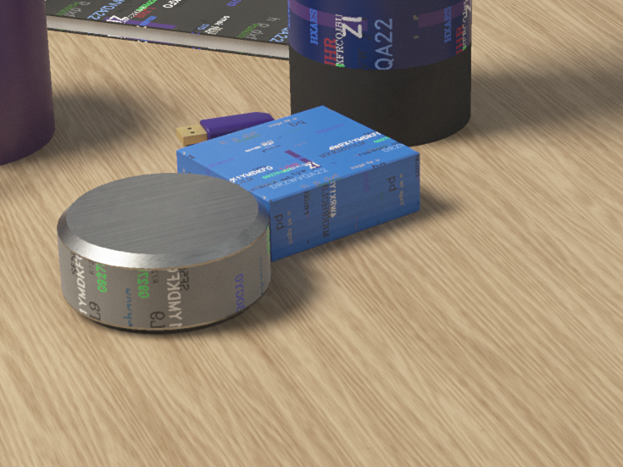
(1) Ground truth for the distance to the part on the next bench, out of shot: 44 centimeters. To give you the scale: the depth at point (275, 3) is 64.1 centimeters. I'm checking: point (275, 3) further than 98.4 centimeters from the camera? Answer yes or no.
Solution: No.
